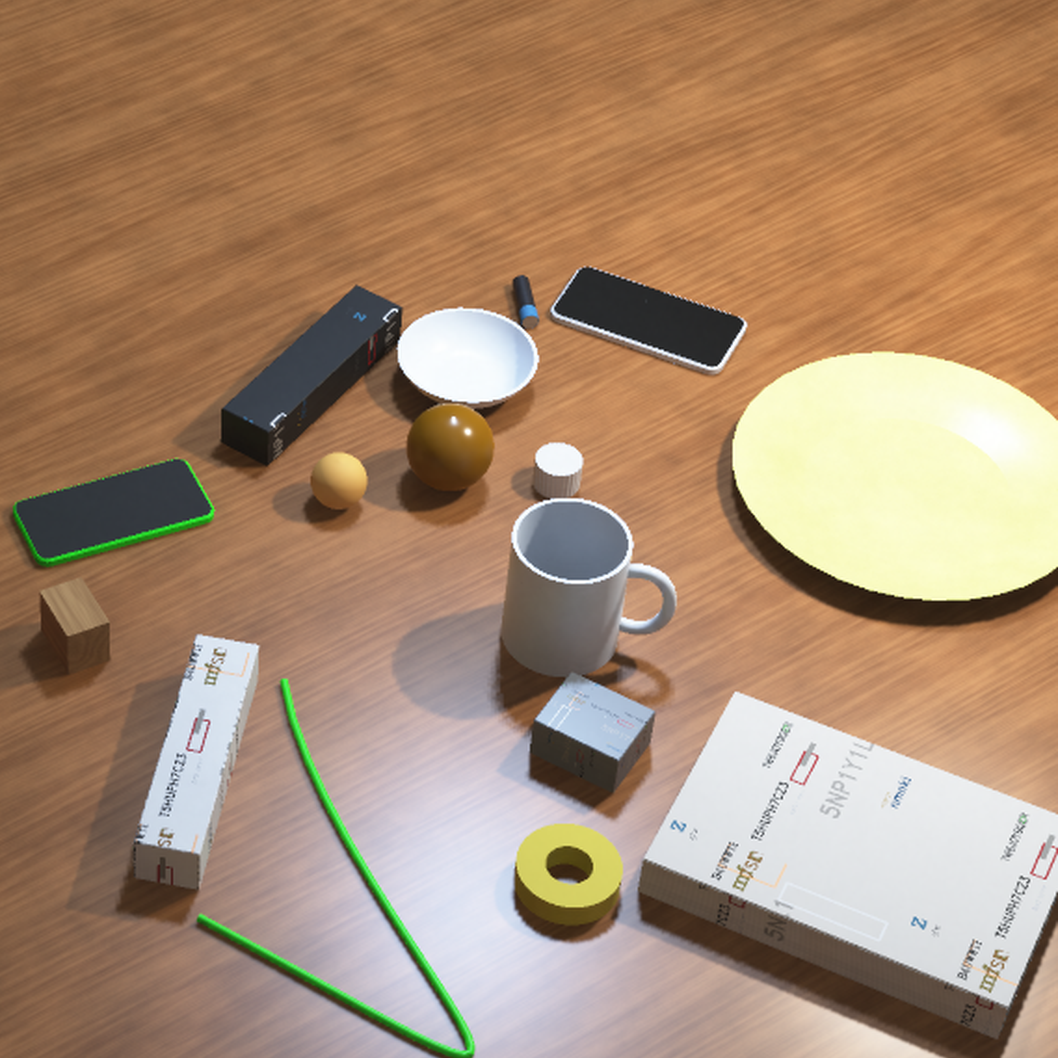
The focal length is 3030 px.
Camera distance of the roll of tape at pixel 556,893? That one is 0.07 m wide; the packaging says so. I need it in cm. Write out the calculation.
Physical size ≈ 7.0 cm (as stated)
Edges: (516, 866), (619, 881)
Size in the image = √((619 − 516)² + (881 − 866)²) = 104 px
Depth = focal length × physical size ÷ size in the image = 3030 × 7.0 ÷ 104 = 203.9 cm
